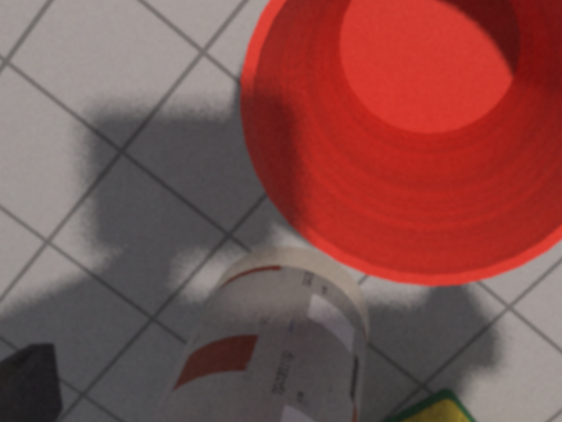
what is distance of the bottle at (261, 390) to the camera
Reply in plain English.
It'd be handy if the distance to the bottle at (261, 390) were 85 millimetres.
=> That's 214 millimetres.
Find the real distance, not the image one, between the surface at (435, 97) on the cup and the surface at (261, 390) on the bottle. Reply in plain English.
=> They're about 108 millimetres apart.
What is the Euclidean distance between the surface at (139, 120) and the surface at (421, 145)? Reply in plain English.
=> Estimated: 97 millimetres.
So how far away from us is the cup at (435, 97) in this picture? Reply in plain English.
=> About 255 millimetres from the camera.
